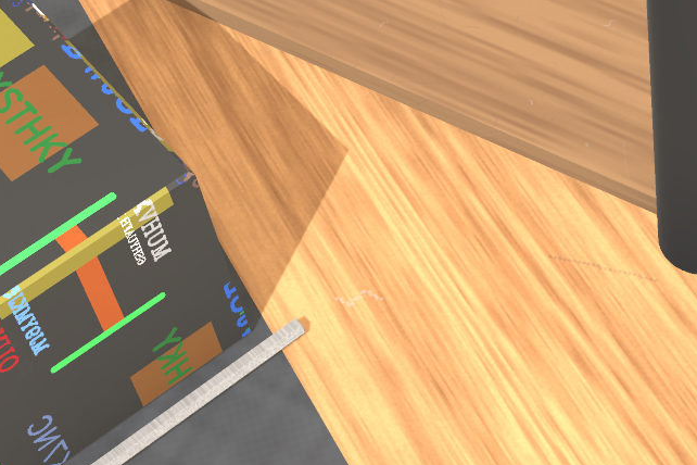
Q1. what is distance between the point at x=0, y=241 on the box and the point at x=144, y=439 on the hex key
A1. 5.2 cm.

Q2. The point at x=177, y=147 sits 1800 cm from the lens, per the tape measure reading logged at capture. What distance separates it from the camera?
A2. About 42 cm, going by the photo. Is 1800 cm a typo?

